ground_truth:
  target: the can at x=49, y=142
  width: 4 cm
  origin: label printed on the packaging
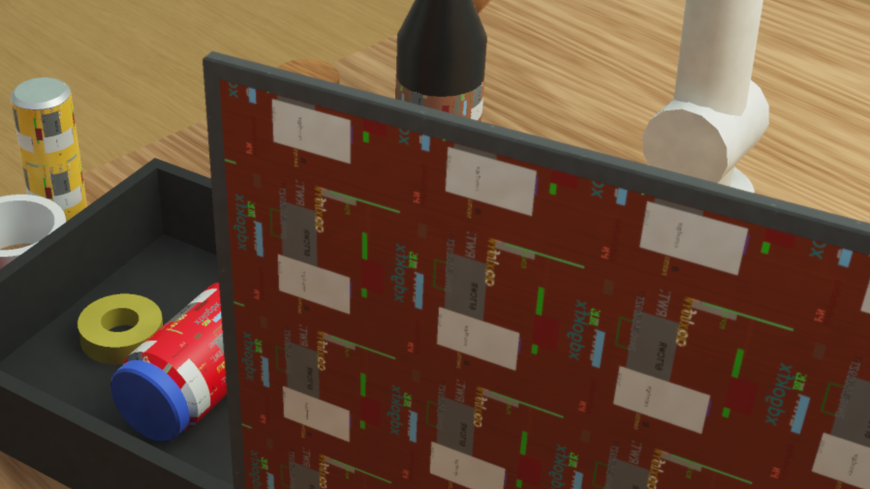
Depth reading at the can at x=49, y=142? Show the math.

Physical size = 4.0 cm (from the question)
Edge pixels: (20, 154), (78, 145)
Apparent size = √((78 − 20)² + (154 − 145)²) = 59 px
Focal length ≈ 1360 px
Distance from the camera = focal length × physical size / apparent size = 1360 × 4.0 / 59 = 92.2 cm
